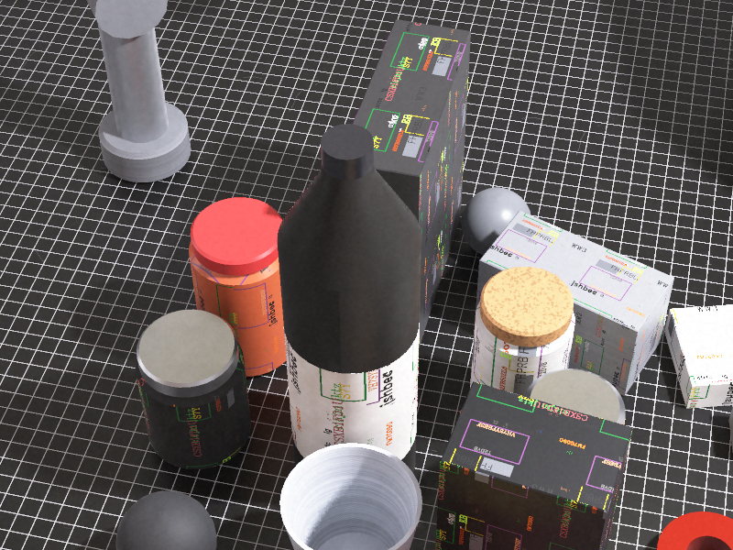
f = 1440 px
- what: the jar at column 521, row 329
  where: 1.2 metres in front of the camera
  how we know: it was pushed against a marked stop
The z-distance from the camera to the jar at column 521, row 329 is 1.2 metres.
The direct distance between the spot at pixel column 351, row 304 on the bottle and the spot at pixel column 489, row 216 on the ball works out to 0.39 metres.
